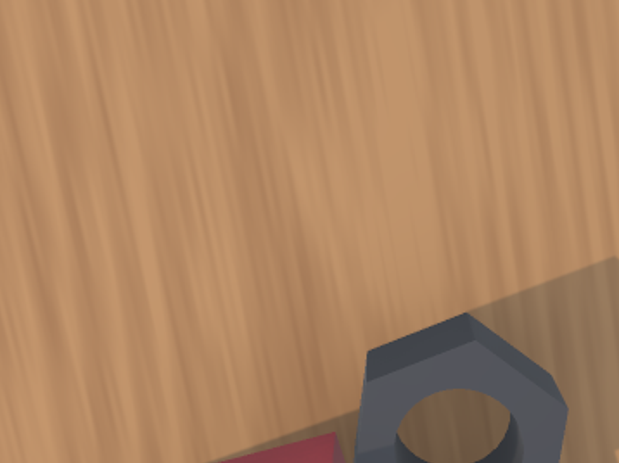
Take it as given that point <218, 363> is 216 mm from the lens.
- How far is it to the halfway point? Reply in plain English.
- Going by the figure you gave, it's 108 mm.
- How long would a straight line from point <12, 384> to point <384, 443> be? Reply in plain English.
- As the crow flies, point <12, 384> to point <384, 443> is 80 mm.
